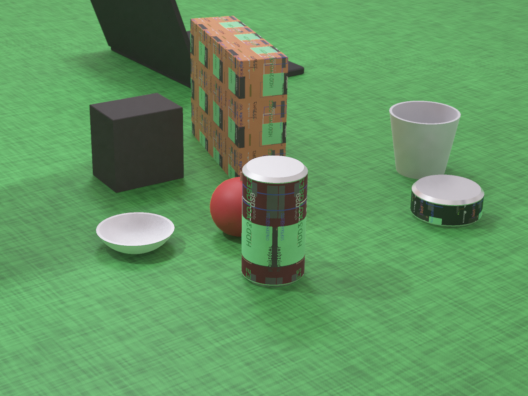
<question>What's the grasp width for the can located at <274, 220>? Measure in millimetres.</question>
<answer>64 millimeters</answer>
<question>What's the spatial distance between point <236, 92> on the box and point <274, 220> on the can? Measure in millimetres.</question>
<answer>274 millimeters</answer>
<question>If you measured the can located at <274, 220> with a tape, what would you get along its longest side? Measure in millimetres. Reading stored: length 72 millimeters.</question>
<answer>72 millimeters</answer>
